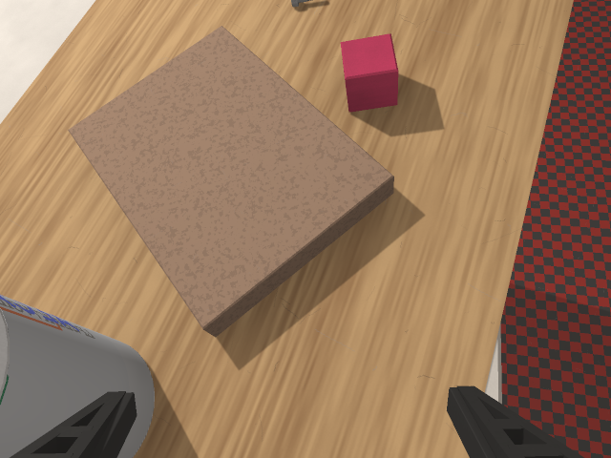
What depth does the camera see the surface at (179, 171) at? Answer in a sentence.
The camera is separated from the surface at (179, 171) by 10.8 inches.

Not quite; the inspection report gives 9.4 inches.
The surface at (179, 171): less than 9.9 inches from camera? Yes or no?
yes

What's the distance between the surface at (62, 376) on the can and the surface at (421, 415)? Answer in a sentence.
The straight-line distance between the surface at (62, 376) on the can and the surface at (421, 415) is 5.4 inches.

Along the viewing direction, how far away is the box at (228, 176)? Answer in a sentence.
The box at (228, 176) is at a depth of 9.1 inches.

